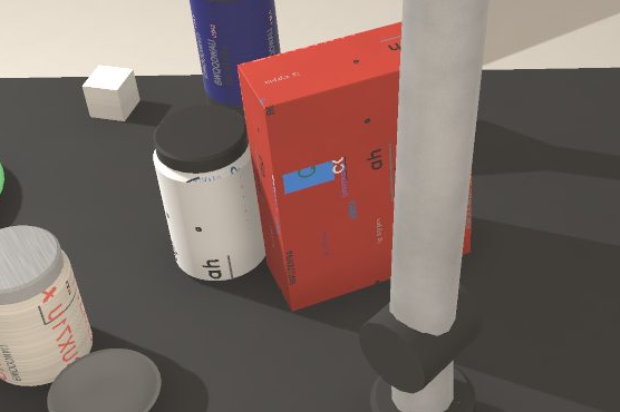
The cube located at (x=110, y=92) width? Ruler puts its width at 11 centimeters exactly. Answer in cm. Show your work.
Actual size ≈ 11.0 cm (from the question)
There's nothing to calculate: the width is 11.0 cm.
